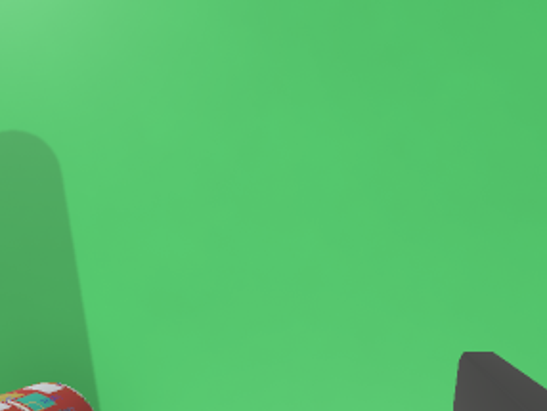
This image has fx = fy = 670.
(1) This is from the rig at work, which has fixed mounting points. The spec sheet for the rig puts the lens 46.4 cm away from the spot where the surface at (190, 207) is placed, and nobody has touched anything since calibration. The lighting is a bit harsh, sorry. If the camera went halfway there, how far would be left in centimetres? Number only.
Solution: 23.2
